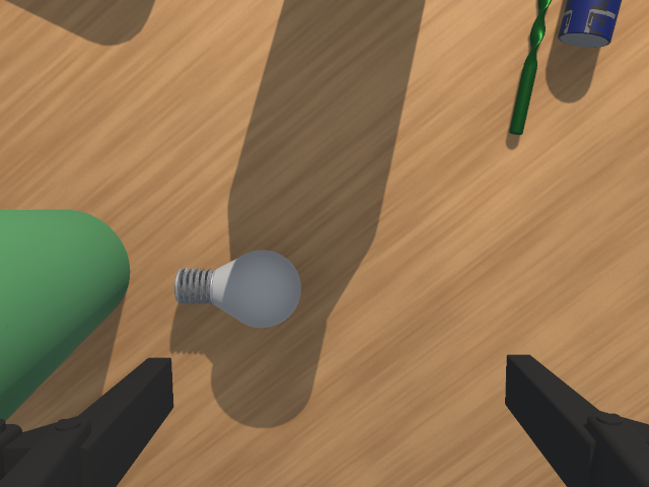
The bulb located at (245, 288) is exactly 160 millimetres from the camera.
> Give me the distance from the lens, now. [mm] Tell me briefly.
According to the information above, 160 millimetres.
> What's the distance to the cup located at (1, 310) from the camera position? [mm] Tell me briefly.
104 millimetres from the camera.
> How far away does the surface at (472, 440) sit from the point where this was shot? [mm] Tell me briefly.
193 millimetres from the camera.
